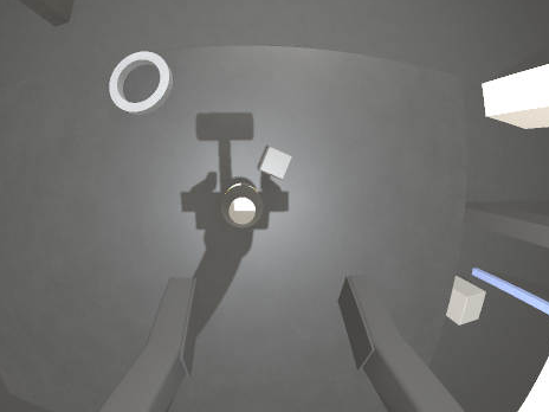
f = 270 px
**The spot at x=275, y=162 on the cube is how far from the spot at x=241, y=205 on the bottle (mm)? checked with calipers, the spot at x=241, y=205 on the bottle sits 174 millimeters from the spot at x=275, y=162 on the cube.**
174

